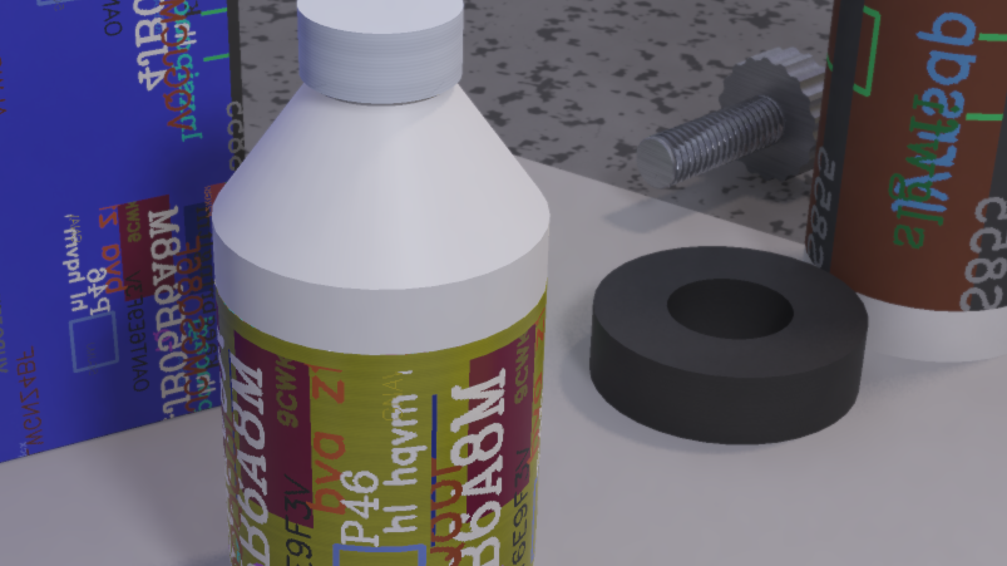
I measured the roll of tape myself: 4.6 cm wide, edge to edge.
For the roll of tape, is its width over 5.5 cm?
no
